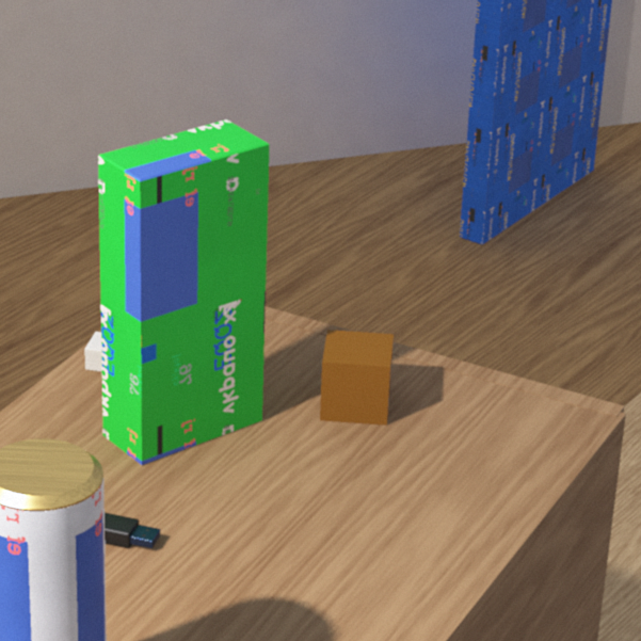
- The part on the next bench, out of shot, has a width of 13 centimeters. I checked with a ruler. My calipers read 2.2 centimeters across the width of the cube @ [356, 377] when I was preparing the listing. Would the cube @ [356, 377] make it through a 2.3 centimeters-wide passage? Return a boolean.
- True
